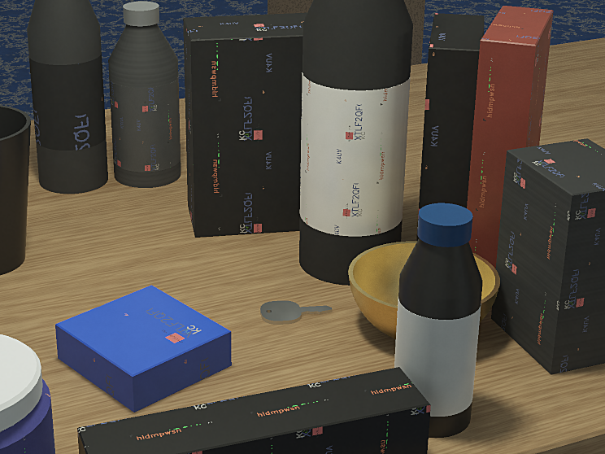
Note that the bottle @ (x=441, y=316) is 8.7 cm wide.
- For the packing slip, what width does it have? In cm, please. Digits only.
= 8.7
